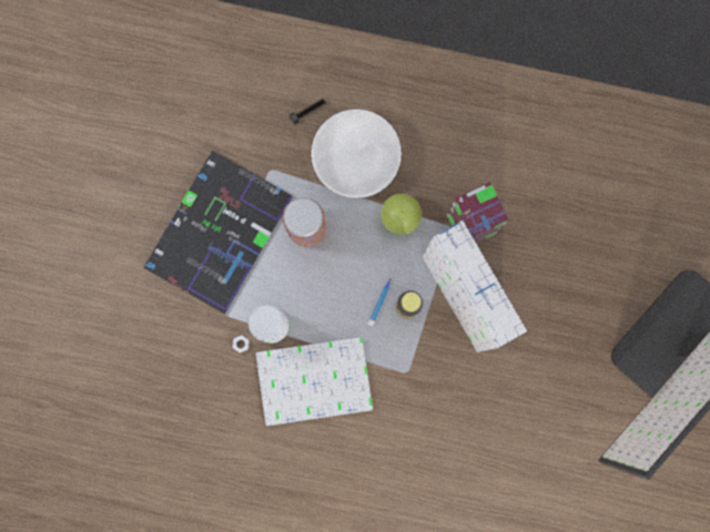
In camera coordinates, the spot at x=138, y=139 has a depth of 7.2 feet.
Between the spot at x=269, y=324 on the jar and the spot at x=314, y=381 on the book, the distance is 0.5 feet.
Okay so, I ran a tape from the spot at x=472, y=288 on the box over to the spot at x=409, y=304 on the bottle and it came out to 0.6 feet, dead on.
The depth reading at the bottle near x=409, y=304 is 6.1 feet.
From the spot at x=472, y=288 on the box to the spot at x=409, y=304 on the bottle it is 0.6 feet.
